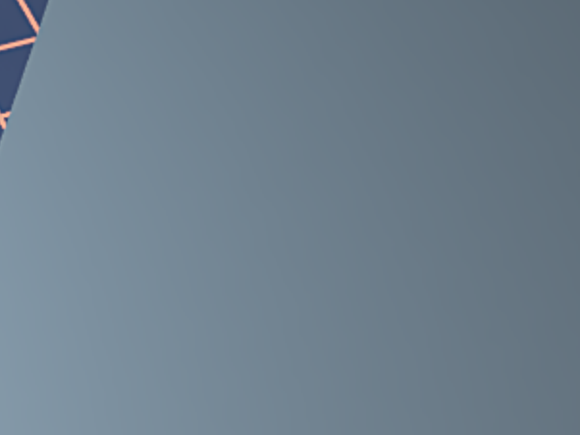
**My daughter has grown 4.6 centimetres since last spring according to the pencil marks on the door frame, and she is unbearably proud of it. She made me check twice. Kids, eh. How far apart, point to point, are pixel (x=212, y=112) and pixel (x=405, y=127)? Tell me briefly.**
roughly 5.4 centimetres

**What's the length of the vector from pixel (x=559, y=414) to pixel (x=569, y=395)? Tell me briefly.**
approx 0.7 centimetres

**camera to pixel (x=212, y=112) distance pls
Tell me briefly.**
Around 85.5 centimetres.

